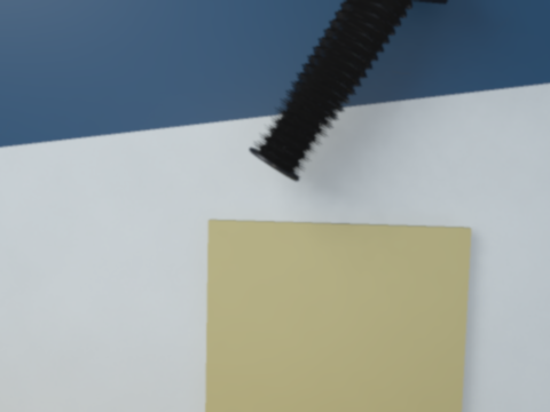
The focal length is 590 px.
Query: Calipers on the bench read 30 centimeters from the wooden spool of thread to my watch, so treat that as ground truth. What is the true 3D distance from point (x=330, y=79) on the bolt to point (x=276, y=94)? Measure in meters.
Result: Around 0.029 meters.
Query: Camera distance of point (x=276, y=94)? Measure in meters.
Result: Estimated at 0.205 meters.
